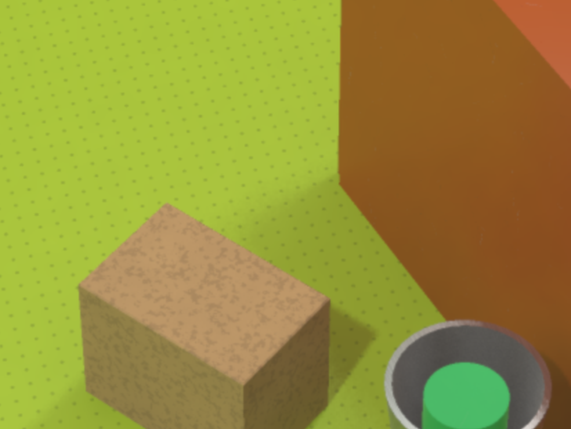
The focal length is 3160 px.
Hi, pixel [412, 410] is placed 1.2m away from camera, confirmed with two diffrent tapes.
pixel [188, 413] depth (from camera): 1.23m
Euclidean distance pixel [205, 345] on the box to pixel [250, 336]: 0.02m
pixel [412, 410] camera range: 1.2m
